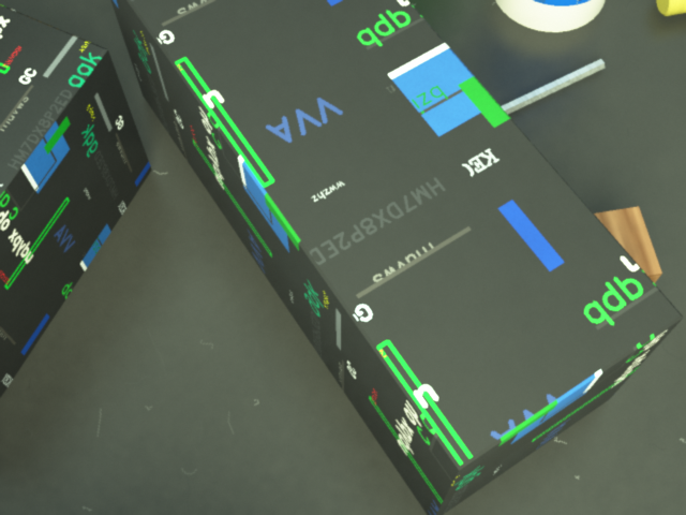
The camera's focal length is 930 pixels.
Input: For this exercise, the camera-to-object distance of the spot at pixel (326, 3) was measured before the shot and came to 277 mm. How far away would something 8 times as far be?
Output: 2216 mm
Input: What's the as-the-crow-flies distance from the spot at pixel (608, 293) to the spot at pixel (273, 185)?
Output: approx. 92 mm
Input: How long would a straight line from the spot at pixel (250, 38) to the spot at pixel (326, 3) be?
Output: approx. 25 mm
